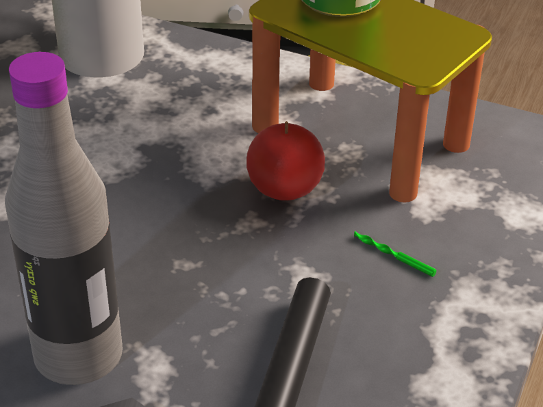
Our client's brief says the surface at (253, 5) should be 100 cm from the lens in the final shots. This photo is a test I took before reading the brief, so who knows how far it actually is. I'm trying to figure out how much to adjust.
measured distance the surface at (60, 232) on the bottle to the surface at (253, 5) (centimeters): 31.4
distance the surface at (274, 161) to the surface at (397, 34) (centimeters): 13.6
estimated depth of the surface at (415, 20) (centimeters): 90.1
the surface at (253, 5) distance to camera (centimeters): 91.4
